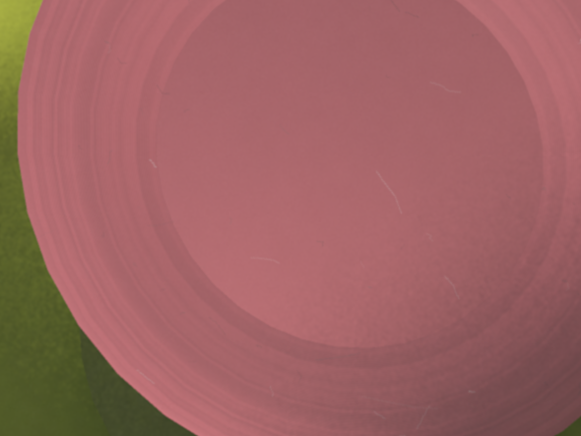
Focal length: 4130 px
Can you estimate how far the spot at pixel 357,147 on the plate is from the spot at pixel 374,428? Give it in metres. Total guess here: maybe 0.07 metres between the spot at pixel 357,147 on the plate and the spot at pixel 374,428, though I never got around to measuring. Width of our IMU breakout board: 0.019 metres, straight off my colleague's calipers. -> ~0.1 metres
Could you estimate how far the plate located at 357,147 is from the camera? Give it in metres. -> Roughly 1.4 metres from the viewpoint.
